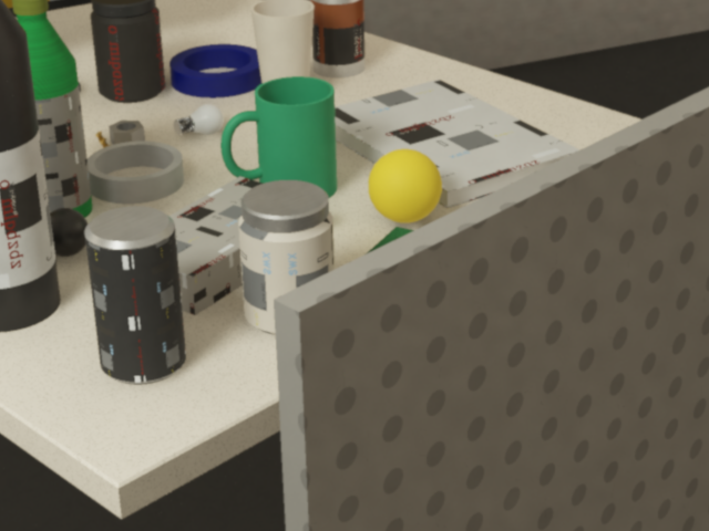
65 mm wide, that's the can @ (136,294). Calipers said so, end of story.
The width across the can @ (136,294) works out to 65 mm.
